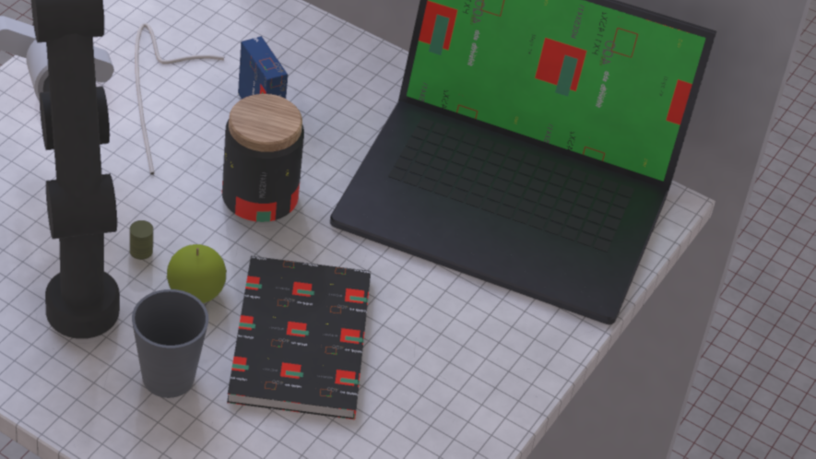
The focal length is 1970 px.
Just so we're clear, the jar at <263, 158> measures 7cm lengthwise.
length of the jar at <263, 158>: 7cm
